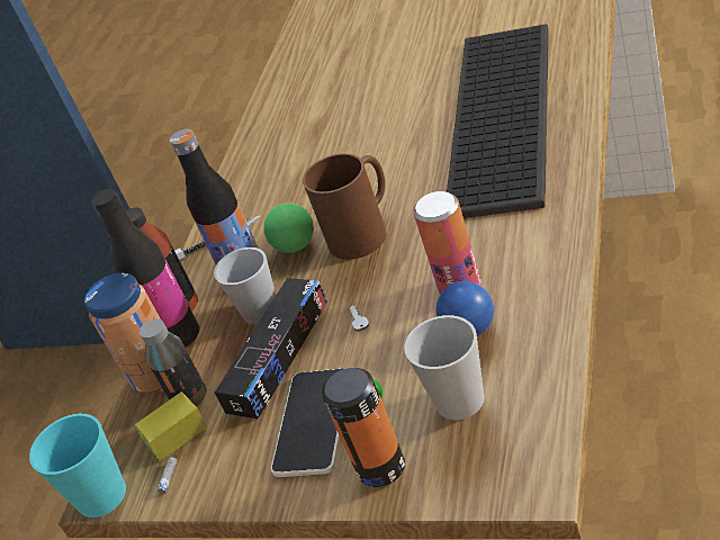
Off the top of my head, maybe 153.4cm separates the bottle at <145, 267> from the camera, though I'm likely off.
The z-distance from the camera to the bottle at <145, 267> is 136.9cm.
